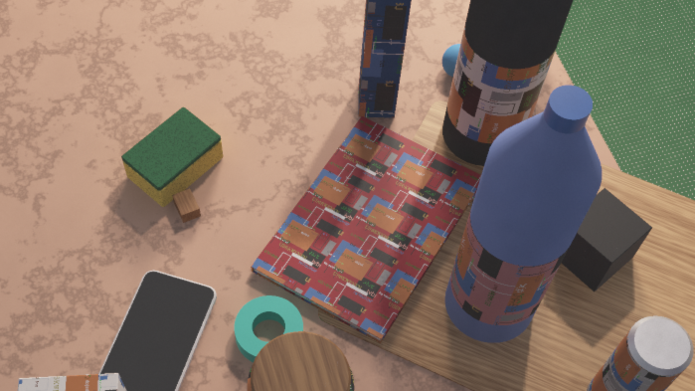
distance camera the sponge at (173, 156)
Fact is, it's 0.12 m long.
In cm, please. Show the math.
Physical size ≈ 12.0 cm (from the question)
Edge pixels: (138, 185), (208, 126)
Size in pixels = √((208 - 138)² + (185 - 126)²) = 92 px
Focal length ≈ 940 px
Depth = focal length × physical size / size in pixels = 940 × 12.0 / 92 = 122.6 cm
